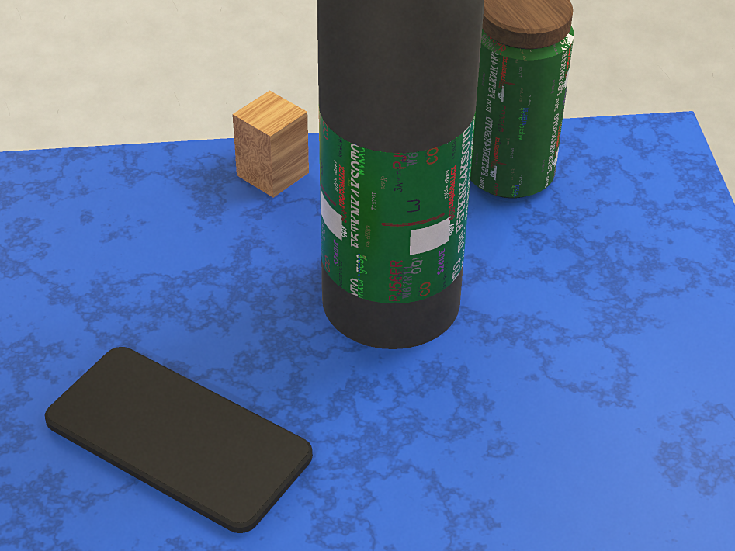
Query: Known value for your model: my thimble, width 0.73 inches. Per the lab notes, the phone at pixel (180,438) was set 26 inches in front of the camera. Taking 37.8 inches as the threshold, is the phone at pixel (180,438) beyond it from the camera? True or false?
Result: False
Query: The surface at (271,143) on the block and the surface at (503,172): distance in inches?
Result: 5.1 inches
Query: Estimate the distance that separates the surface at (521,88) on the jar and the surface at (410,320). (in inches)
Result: 5.5 inches
